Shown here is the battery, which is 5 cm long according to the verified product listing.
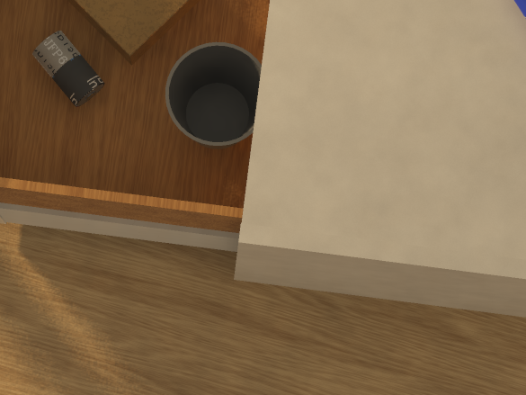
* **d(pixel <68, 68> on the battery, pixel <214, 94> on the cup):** 10 cm.
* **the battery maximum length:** 5 cm.
